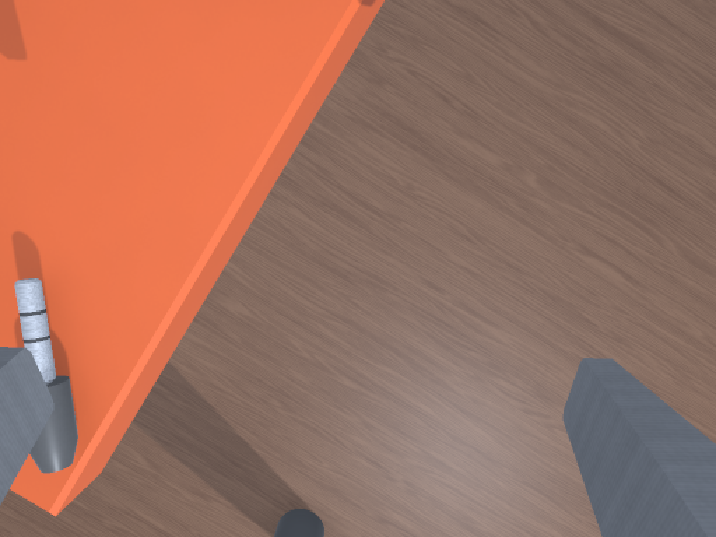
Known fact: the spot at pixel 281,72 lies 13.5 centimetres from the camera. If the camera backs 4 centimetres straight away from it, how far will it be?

17.5 centimetres

